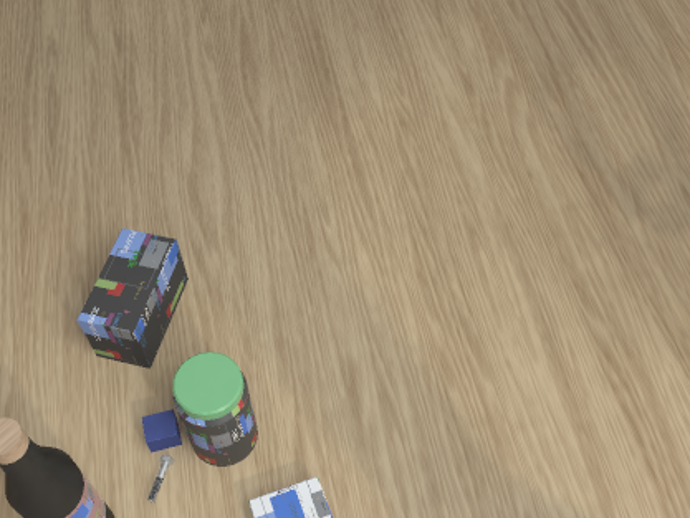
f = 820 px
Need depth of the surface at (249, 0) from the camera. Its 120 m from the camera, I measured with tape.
It looks closer to 124.1 centimetres, so I'd double-check that 120 m.
